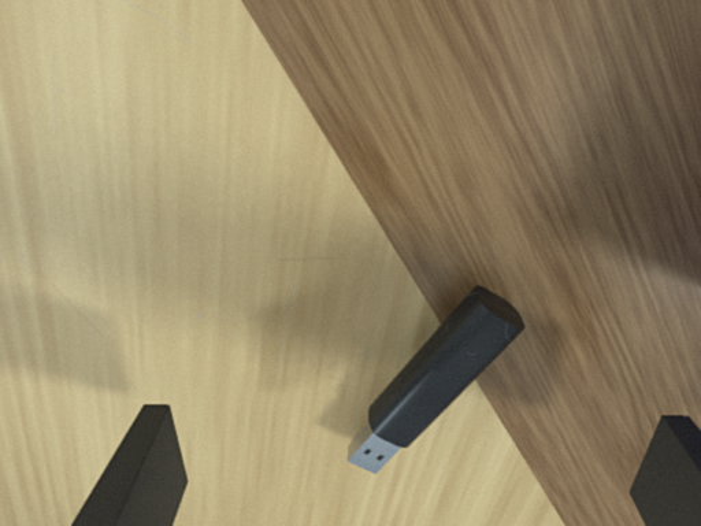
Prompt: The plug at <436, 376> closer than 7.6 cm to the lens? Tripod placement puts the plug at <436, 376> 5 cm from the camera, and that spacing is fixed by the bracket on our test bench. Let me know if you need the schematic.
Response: yes

